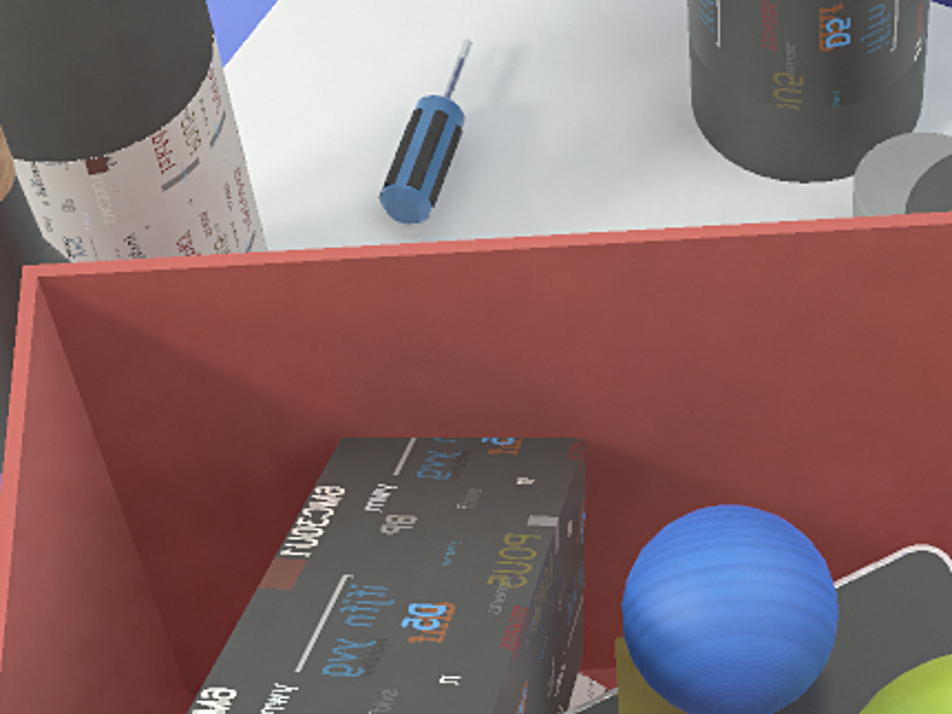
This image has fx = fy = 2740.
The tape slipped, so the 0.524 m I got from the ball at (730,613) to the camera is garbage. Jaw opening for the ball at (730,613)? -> 0.055 m
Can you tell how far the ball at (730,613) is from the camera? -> 0.689 m
